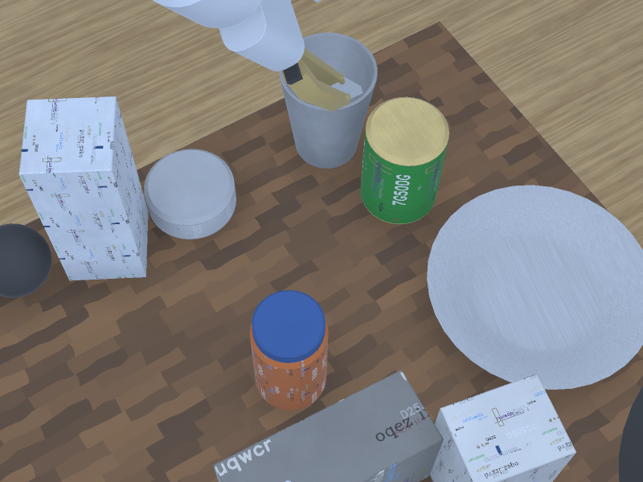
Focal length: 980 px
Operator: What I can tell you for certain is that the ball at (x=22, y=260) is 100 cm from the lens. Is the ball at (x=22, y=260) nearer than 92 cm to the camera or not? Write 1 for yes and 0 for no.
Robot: 0
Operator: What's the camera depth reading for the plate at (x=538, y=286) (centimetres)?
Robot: 106.5
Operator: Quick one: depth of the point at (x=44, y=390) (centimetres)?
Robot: 100.6
